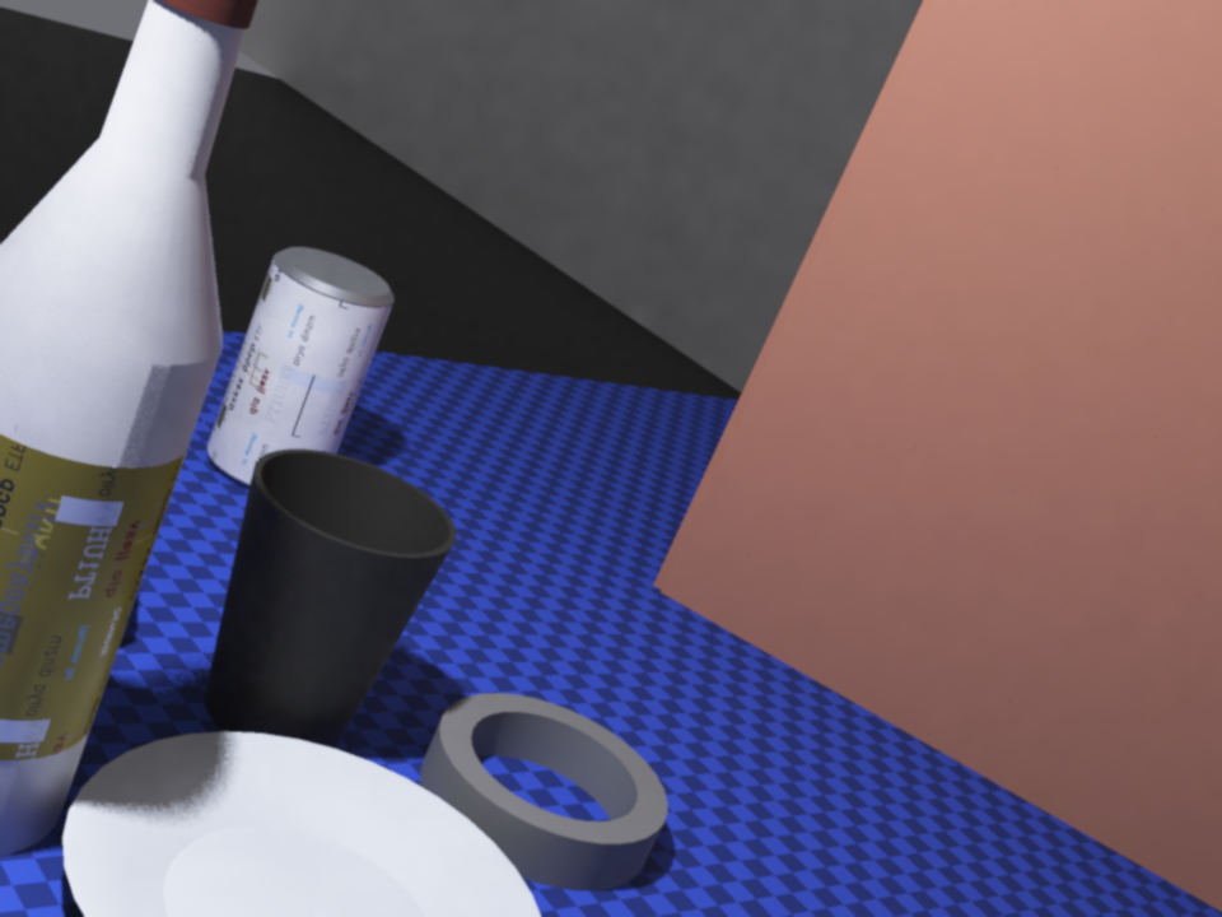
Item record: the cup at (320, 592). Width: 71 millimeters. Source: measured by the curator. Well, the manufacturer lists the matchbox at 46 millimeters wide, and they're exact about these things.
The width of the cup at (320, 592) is 71 millimeters.
